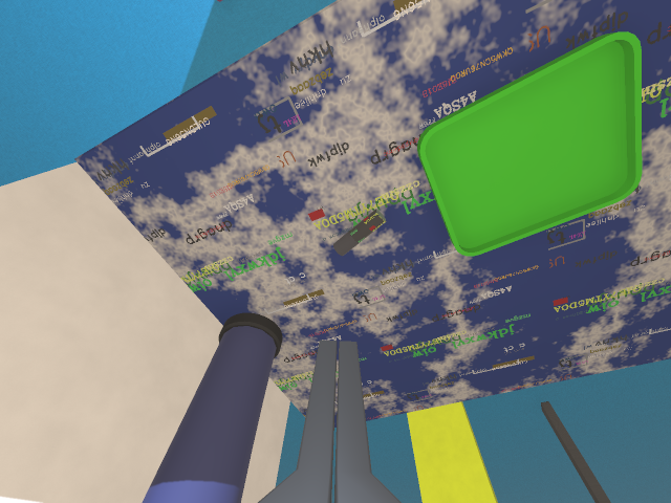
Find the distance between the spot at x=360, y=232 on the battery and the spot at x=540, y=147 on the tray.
around 0.192 metres
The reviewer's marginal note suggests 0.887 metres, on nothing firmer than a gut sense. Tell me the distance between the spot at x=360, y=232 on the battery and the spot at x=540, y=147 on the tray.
around 0.192 metres
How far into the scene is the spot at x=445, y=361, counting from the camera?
around 0.449 metres
